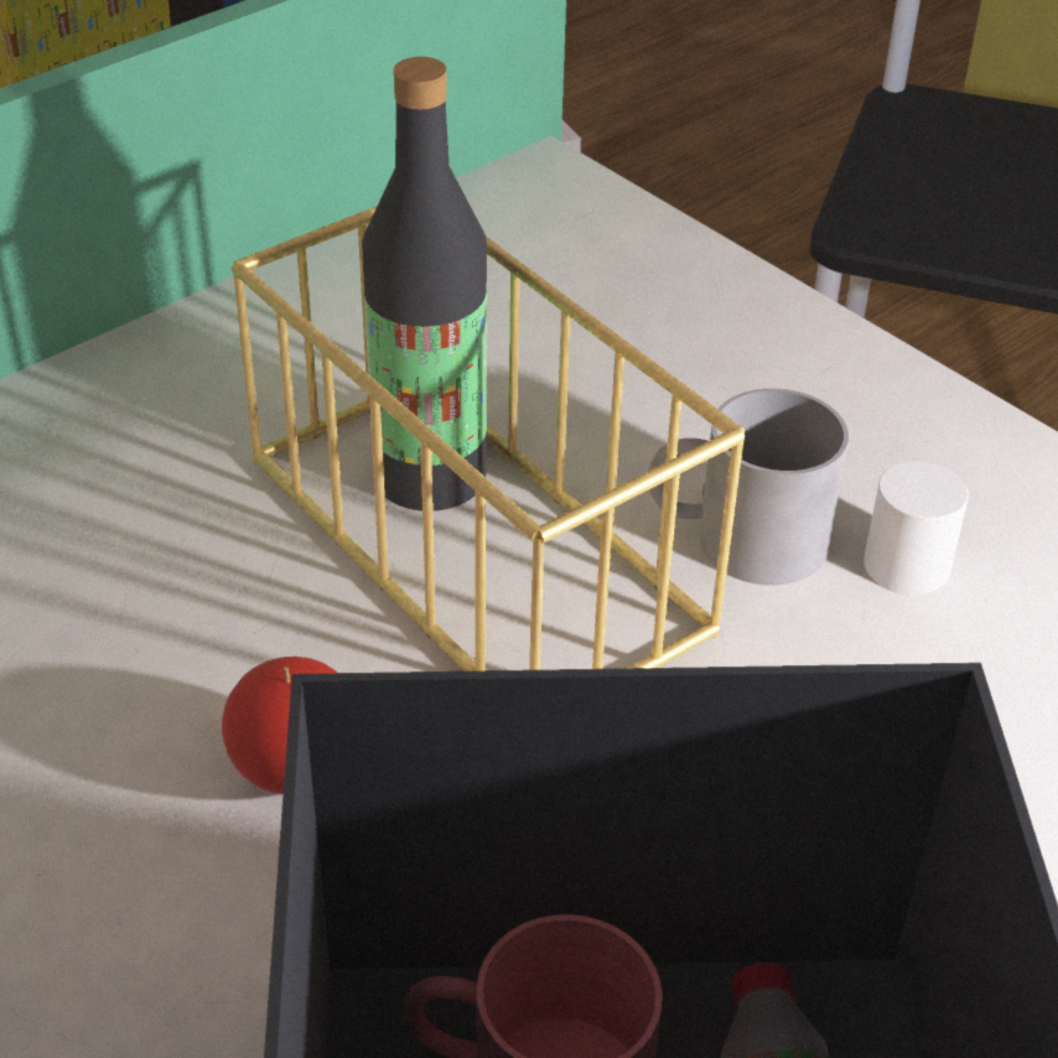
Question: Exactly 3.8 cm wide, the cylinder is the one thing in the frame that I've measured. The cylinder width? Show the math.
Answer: Actual span = 3.8 cm (your figure)
There's nothing to calculate: the width is 3.8 cm.
